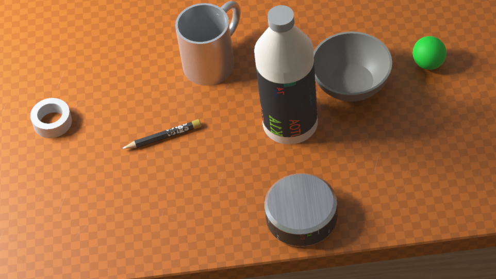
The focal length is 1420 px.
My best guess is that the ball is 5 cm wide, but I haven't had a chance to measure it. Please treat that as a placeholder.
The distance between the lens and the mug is 176 cm.
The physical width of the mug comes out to 7 cm.
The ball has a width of 4 cm.
